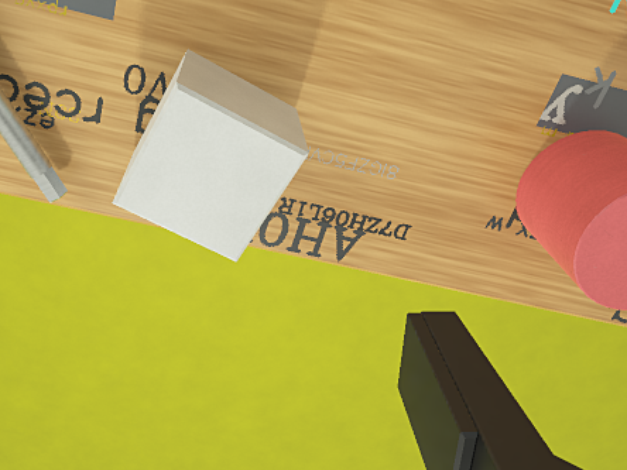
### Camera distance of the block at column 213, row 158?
about 0.15 m

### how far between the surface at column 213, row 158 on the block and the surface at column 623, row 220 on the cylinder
about 0.115 m

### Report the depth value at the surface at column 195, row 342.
about 1.274 m

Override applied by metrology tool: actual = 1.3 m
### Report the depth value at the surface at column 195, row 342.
1.3 m

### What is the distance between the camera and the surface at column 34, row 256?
about 1.142 m

